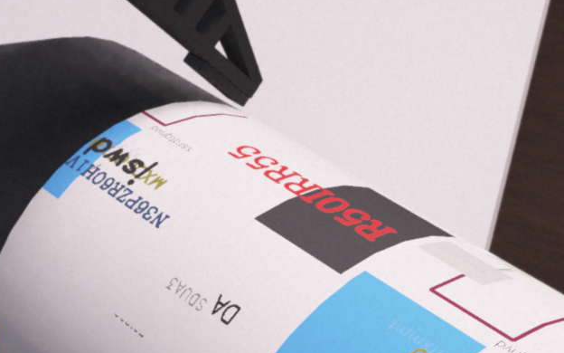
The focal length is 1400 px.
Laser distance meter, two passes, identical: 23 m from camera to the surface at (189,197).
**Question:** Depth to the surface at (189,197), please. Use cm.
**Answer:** It looks closer to 23 cm, so I'd double-check that 23 m.

